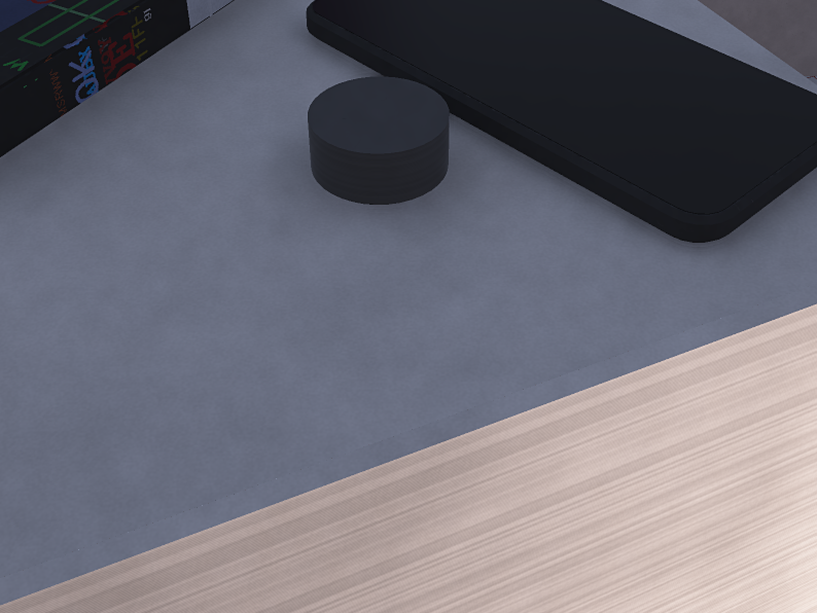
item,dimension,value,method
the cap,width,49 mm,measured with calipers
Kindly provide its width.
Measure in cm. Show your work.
Actual size = 4.9 cm (from the question)
There's nothing to calculate: the width is 4.9 cm.
